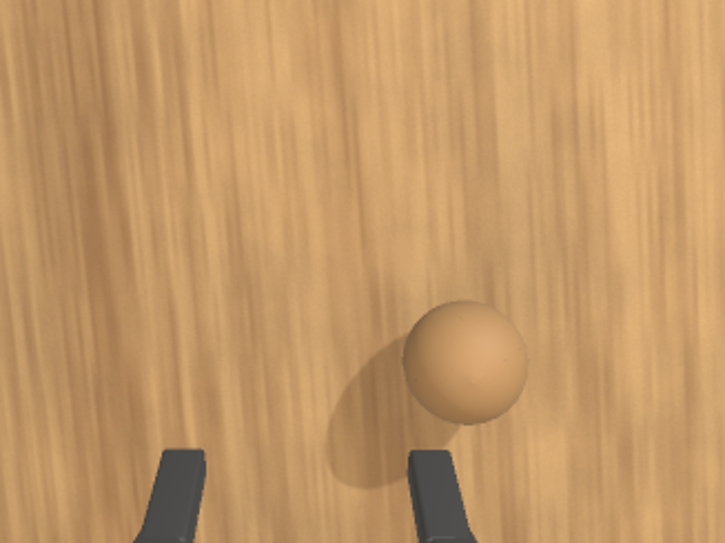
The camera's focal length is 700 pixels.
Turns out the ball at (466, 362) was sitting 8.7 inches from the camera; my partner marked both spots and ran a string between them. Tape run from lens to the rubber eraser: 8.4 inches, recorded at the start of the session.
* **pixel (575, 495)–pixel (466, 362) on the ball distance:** 3.4 inches
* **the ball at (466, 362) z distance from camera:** 8.7 inches
